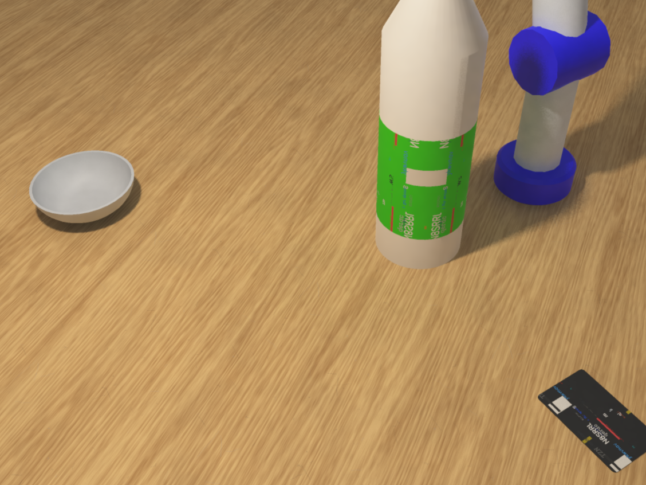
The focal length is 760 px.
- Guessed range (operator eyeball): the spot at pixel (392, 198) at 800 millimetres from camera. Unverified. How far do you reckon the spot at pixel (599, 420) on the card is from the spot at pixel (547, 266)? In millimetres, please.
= 179
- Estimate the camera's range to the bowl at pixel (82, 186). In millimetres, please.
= 857
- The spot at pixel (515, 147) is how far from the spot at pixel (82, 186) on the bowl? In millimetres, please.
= 488
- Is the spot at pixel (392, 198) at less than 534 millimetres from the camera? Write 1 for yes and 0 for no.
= 0
